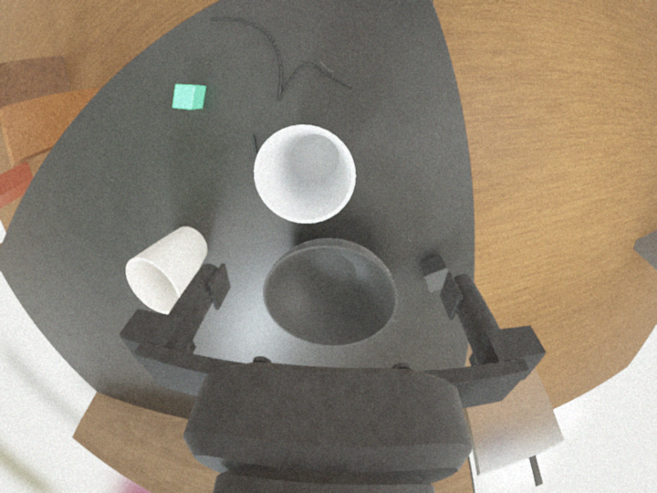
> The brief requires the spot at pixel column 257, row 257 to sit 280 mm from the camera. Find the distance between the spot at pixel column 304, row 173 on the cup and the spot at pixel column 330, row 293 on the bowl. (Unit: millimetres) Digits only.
180
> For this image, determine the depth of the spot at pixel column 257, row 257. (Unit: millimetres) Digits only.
368
